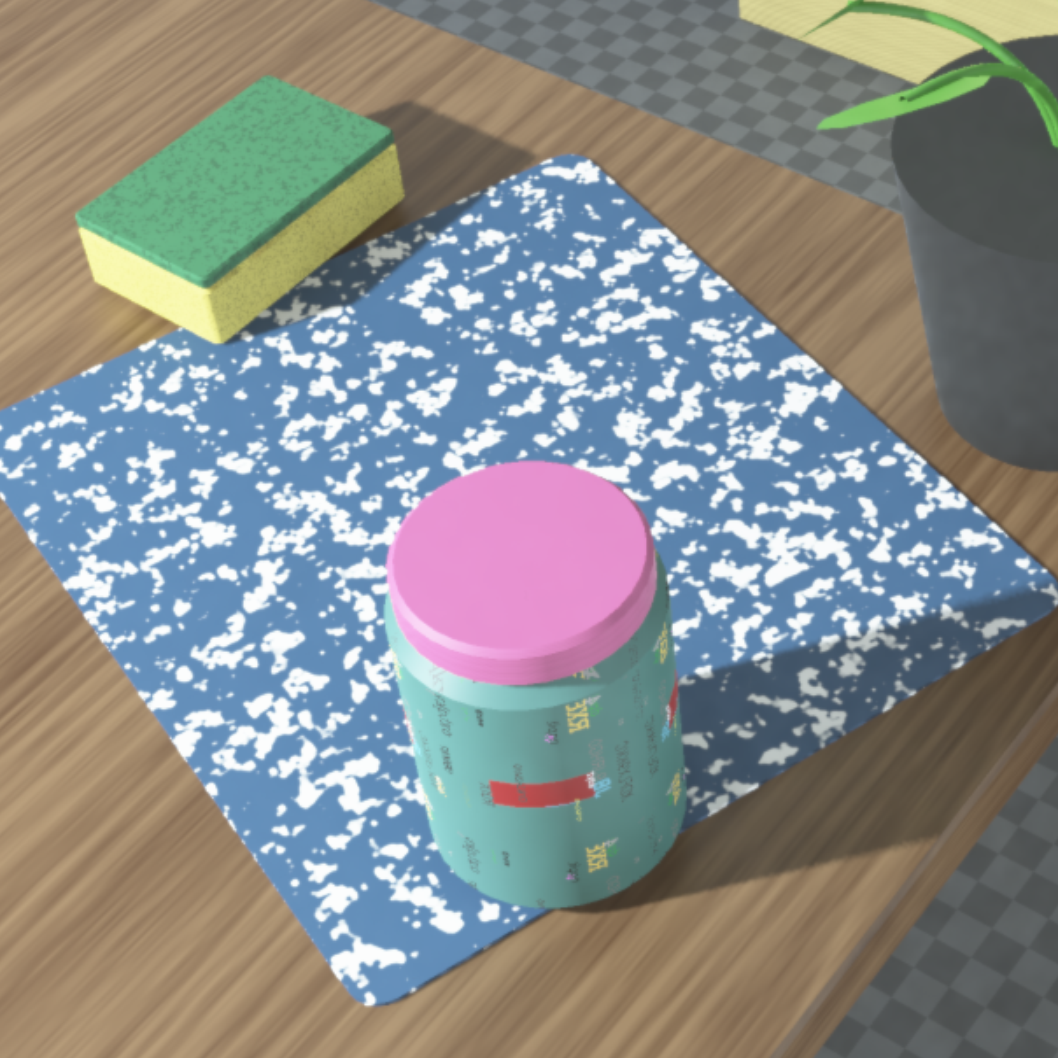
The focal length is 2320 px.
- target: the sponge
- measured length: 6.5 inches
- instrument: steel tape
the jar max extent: 7.6 inches
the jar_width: 4.3 inches
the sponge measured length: 6.5 inches
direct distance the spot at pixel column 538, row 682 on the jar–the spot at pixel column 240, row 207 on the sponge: 18.9 inches
